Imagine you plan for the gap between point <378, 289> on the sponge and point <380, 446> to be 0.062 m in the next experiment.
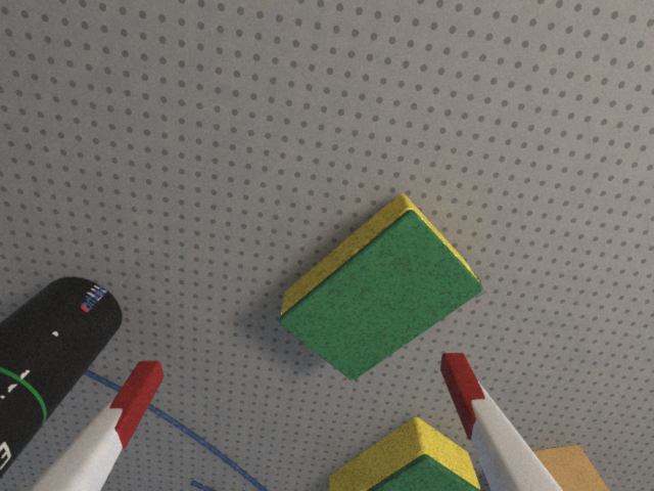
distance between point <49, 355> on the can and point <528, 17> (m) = 0.3
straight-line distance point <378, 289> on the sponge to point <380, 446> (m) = 0.174
